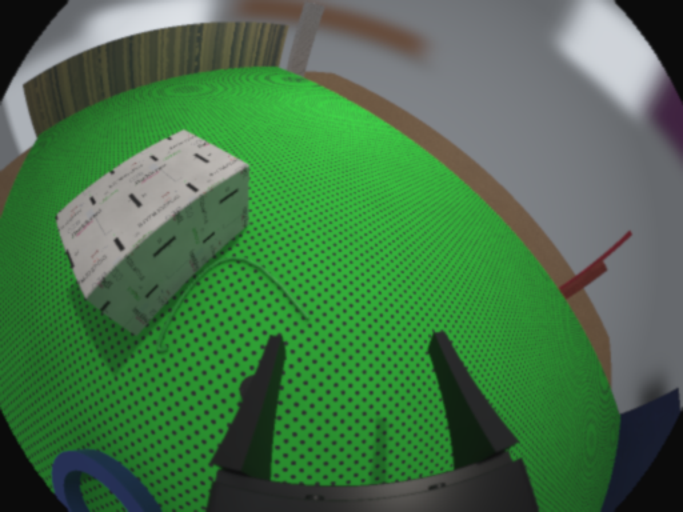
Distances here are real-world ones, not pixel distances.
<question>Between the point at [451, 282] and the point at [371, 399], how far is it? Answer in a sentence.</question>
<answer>Between the point at [371, 399] and the point at [451, 282], the distance is 17.1 cm.</answer>
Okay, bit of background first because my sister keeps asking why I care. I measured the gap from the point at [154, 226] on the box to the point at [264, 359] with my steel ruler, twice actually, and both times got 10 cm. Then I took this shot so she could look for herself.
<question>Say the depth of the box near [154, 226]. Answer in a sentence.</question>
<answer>In camera coordinates, the box near [154, 226] has a depth of 10.4 cm.</answer>
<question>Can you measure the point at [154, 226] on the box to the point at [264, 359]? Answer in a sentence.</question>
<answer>The distance from the point at [154, 226] on the box to the point at [264, 359] is 10 cm.</answer>
